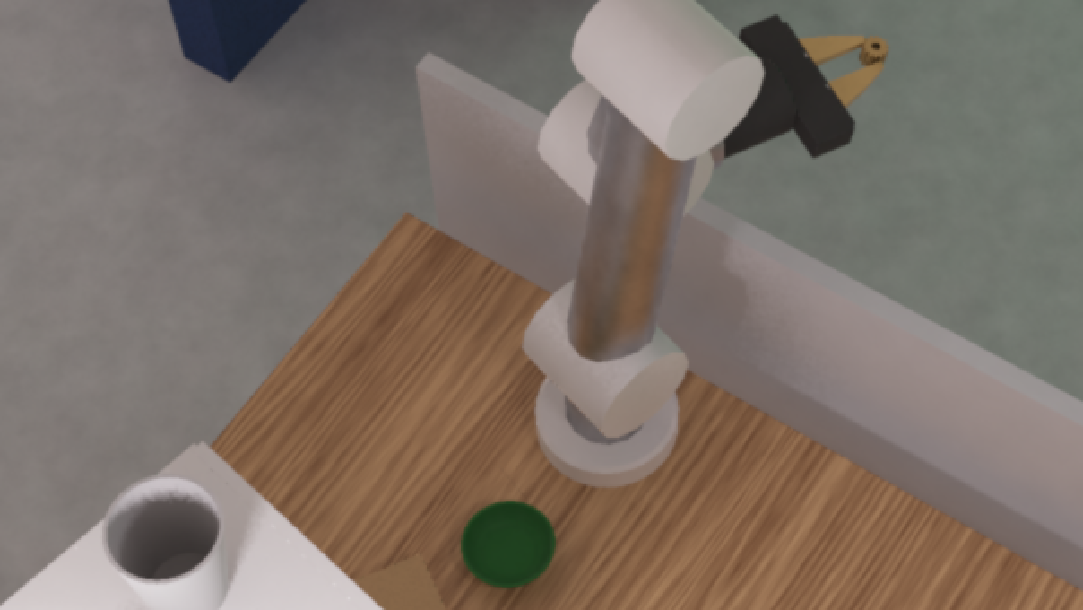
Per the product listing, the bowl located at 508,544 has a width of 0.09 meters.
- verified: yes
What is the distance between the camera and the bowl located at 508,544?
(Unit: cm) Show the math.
Physical size = 9.0 cm, as given
Edge pixels: (461, 544), (554, 544)
Size in pixels = 554 - 461 = 93 px
Focal length: about 2340 px
Distance from the camera = focal length * physical size / size in pixels = 2340 * 9.0 / 93 = 226.5 cm
